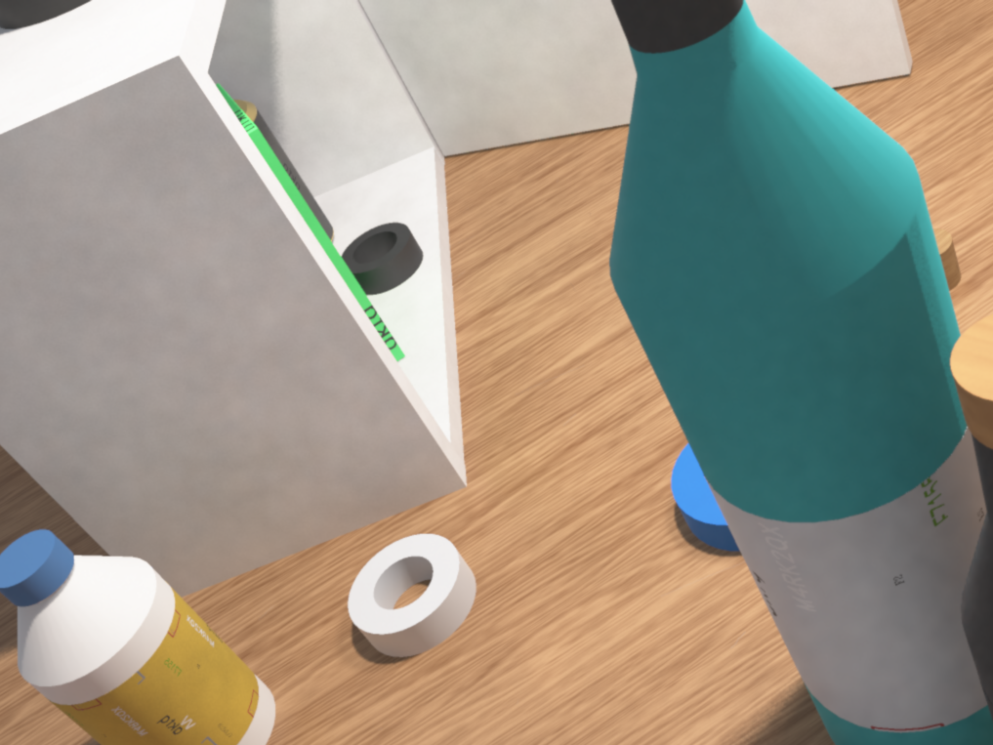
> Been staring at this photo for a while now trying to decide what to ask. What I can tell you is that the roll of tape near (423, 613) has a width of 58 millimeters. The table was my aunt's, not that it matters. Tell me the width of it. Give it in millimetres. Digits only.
58
